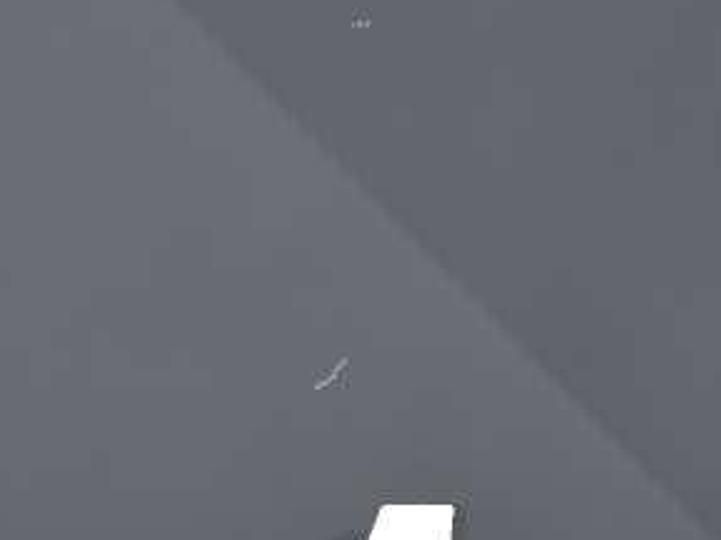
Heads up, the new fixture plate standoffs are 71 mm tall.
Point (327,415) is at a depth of 137 mm.
